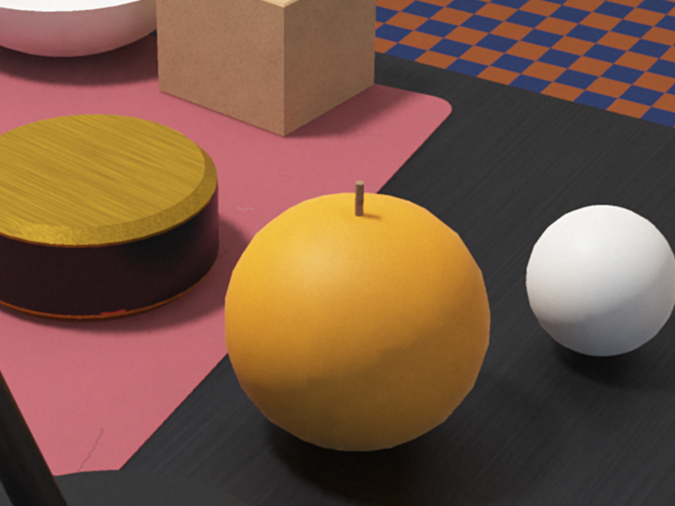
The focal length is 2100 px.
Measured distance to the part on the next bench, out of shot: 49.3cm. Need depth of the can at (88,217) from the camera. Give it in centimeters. Maybe 65.4 cm.
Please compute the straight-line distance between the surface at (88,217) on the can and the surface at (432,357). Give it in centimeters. roughly 13.6 cm
